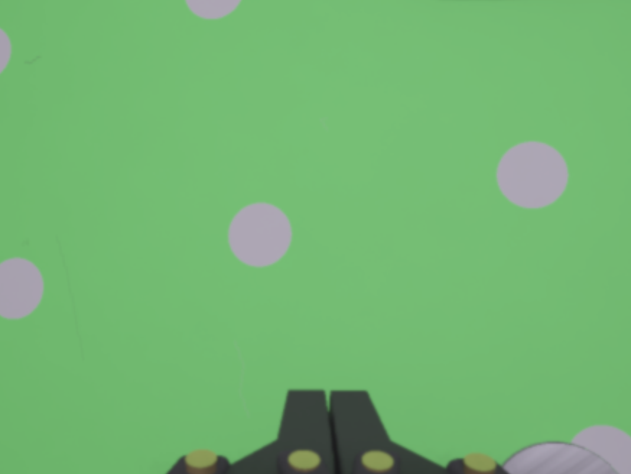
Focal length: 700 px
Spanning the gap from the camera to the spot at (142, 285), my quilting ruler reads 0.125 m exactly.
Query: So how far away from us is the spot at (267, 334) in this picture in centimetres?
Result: 12.1
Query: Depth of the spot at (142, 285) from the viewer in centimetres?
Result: 12.5
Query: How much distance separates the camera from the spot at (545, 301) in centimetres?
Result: 11.6
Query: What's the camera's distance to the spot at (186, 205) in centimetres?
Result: 12.6
